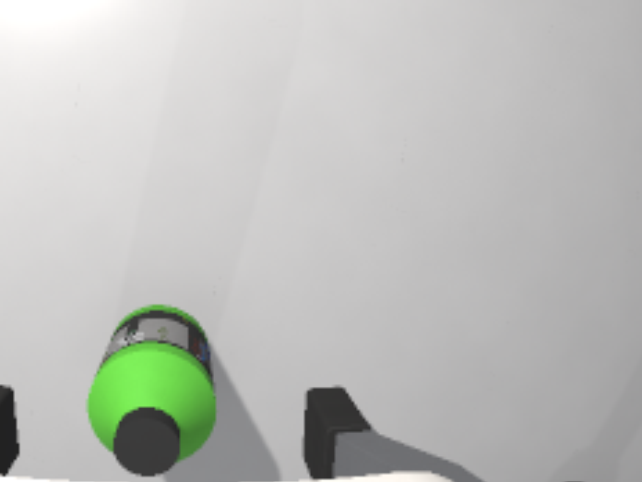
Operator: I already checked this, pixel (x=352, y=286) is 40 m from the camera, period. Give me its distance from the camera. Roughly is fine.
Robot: I think there's been a mix-up: it looks like 40 centimetres, not 40 m.
